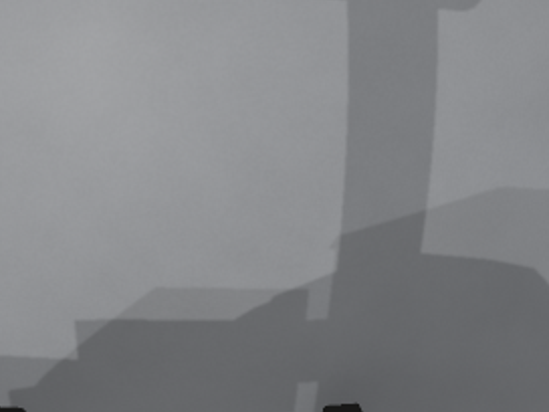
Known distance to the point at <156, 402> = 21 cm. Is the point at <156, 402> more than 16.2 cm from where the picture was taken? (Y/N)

Y

